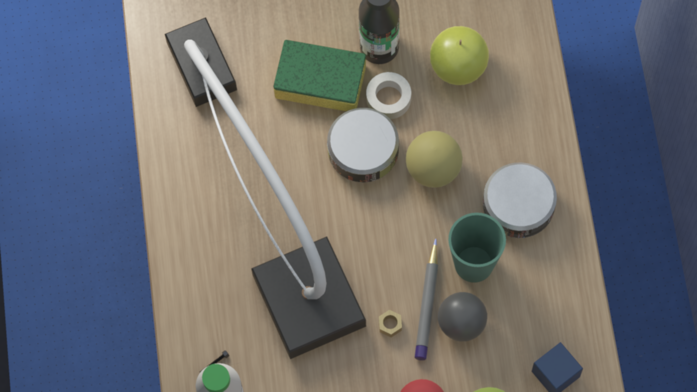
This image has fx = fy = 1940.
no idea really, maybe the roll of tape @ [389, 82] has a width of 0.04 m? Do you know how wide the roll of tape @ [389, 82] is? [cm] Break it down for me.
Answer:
Depth ≈ 233.2 cm
Endpoints: (369, 83), (409, 104)
Apparent span = √((409 − 369)² + (104 − 83)²) = 45 px
Actual span = depth × apparent span / focal length = 233.2 × 45 / 1940 = 5.4 cm
